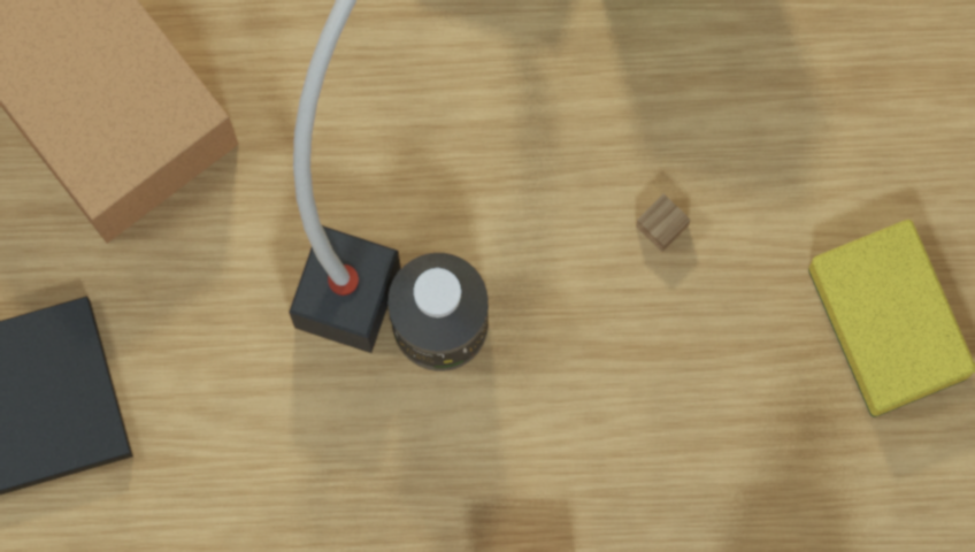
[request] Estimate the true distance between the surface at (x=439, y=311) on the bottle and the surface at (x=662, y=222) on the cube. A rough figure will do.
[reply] 0.2m
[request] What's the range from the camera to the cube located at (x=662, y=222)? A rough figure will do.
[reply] 2.4m
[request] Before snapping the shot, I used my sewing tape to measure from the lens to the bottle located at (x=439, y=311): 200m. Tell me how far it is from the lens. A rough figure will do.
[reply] That 200m doesn't fit this picture. I'd estimate 2.3m.
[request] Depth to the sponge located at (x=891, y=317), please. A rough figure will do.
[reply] 2.4m
